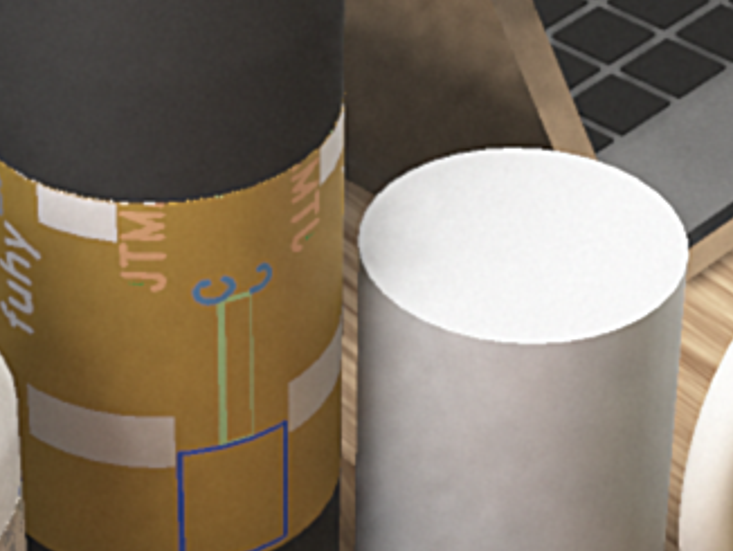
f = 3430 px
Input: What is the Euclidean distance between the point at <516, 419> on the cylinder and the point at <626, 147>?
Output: 16.3 cm
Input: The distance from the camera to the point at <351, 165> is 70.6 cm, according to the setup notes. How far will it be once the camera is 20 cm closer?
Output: 50.6 cm
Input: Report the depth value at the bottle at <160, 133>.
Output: 50.4 cm
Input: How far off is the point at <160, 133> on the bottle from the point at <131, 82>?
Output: 1 cm
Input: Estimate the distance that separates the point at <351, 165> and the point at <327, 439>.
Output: 15.2 cm
